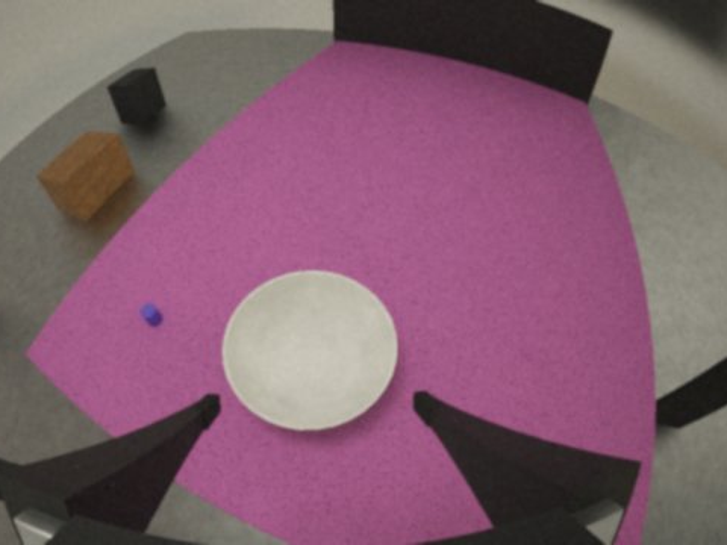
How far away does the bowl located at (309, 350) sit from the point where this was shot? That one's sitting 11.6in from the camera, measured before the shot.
That's 11.6in.
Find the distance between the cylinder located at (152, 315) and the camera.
The depth is 11.2in.
